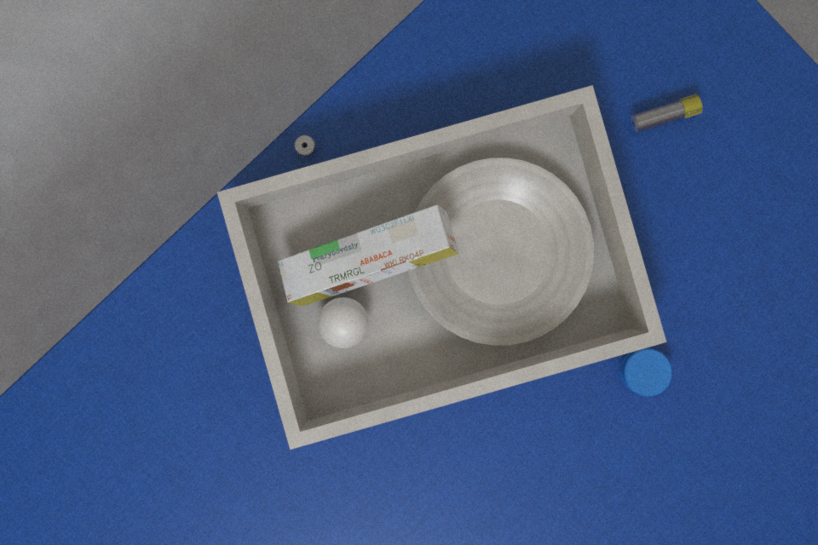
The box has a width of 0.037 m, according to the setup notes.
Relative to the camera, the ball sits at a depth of 0.662 m.
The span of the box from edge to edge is 0.037 m.
